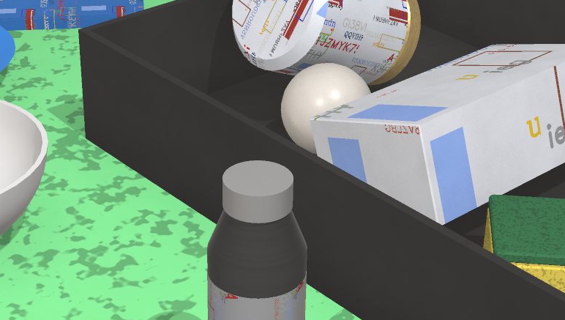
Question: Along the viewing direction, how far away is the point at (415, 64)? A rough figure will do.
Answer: 89 cm

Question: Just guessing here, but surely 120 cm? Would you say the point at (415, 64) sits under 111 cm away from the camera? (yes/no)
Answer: yes

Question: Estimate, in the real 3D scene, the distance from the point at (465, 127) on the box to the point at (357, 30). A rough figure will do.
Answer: 14 cm

